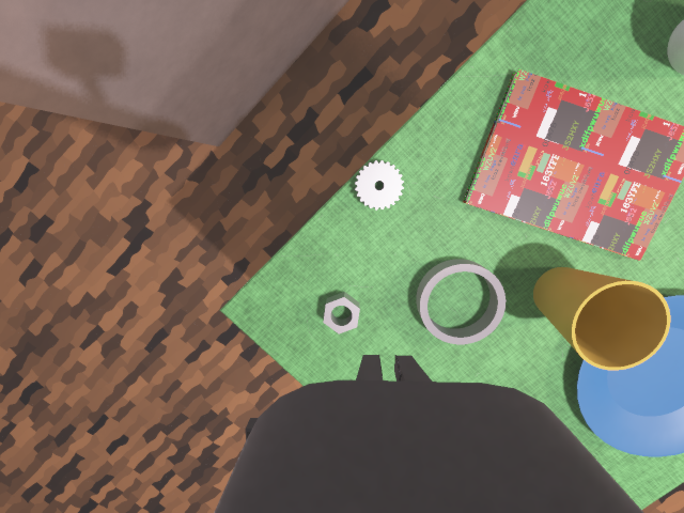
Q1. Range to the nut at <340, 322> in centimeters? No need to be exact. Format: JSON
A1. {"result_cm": 43}

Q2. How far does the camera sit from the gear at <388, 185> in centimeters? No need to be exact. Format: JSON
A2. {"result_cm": 39}

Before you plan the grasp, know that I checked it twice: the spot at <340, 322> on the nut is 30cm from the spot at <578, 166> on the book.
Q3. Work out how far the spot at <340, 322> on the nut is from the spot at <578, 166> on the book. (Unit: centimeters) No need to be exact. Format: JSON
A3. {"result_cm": 30}

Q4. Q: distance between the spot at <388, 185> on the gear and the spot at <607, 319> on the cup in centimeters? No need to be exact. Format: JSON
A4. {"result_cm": 26}

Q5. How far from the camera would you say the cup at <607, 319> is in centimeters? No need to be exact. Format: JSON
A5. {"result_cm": 38}

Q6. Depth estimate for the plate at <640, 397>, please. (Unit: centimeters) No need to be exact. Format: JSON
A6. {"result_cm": 44}

